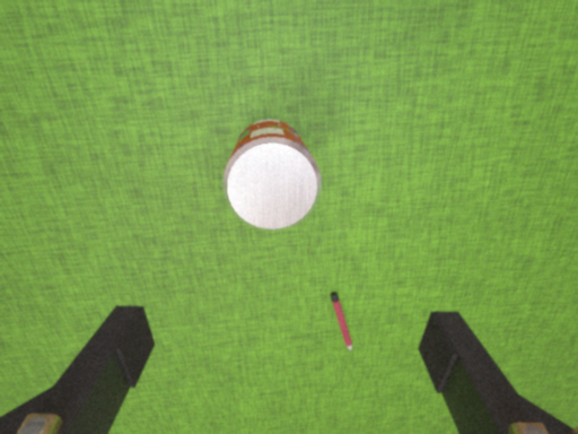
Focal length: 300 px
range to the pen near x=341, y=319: 41 centimeters
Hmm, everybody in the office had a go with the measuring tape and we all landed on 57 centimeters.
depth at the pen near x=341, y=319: 57 centimeters
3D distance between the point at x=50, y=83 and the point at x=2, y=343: 49 centimeters
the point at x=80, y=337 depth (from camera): 56 centimeters
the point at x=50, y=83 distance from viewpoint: 38 centimeters
